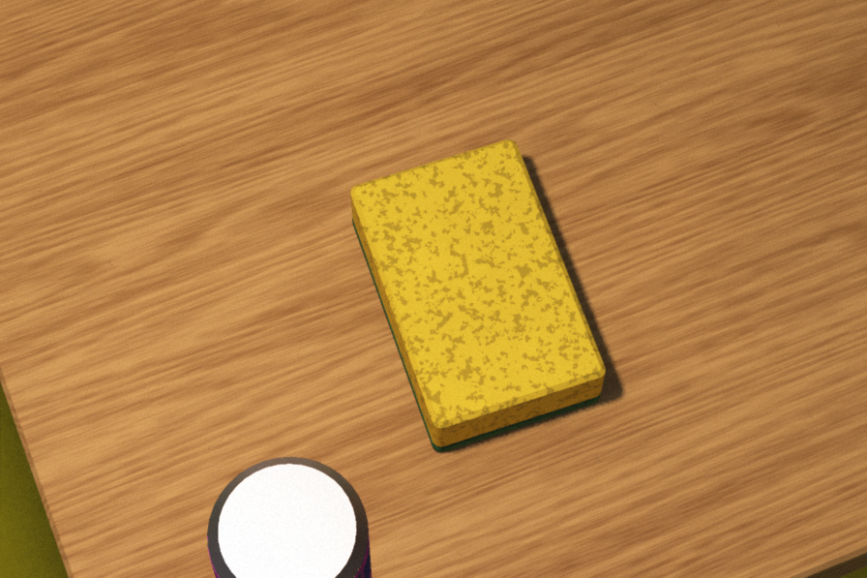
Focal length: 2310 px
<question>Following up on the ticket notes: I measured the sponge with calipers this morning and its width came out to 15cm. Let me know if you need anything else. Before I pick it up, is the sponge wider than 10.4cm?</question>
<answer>yes</answer>
